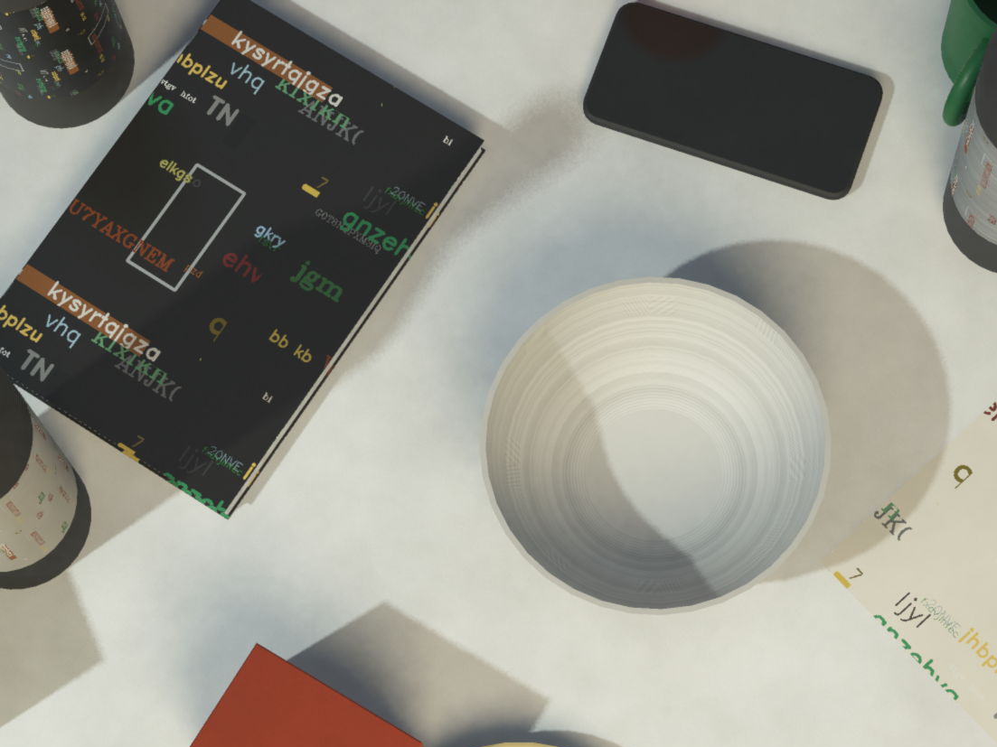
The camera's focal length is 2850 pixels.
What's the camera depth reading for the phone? 1.53 metres
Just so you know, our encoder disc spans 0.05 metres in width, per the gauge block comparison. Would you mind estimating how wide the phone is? 0.07 metres
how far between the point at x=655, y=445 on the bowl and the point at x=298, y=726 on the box 0.24 metres
